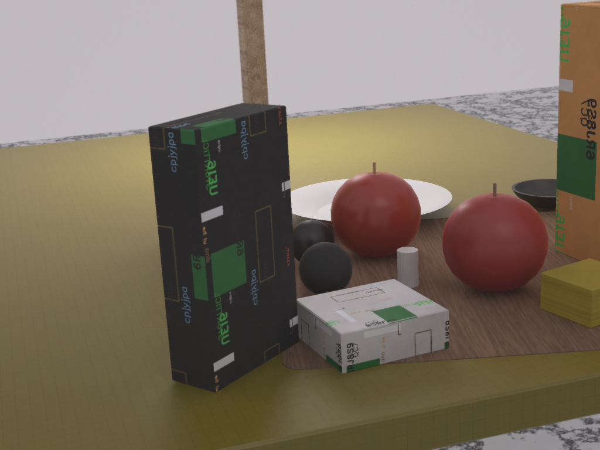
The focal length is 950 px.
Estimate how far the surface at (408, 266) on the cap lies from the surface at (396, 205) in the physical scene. Roughly 6.9 cm.
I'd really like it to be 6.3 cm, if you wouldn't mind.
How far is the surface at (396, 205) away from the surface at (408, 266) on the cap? They're about 6.9 cm apart.
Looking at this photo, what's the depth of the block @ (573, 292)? That's 67.9 cm.
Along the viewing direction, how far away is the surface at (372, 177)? Depth: 82.9 cm.
